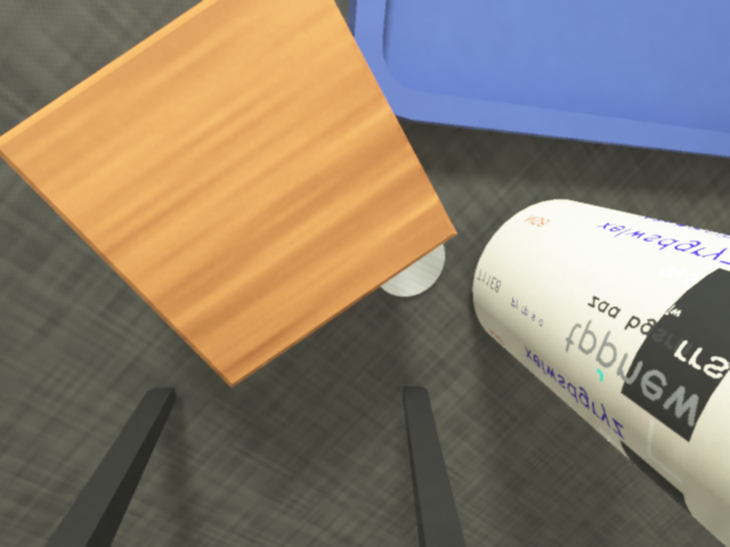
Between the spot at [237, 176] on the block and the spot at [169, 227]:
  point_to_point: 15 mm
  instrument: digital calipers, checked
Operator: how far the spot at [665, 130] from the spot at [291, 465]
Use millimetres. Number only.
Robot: 189
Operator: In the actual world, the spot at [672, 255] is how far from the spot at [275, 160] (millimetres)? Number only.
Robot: 90
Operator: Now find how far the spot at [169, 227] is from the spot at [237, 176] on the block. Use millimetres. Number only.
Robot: 15
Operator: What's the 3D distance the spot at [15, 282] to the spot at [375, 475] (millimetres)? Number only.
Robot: 151
